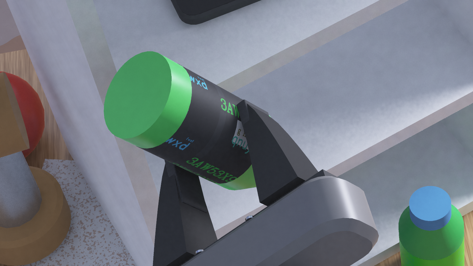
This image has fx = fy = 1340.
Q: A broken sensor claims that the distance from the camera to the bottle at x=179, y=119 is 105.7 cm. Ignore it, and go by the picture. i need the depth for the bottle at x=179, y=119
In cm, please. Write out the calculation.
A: Real size ≈ 7.9 cm
Edge pixels: (111, 82), (248, 148)
Size in pixels = √((248 − 111)² + (148 − 82)²) = 152 px
Distance from the camera = focal length × real size ÷ size in pixels = 1340 × 7.9 ÷ 152 = 69.6 cm
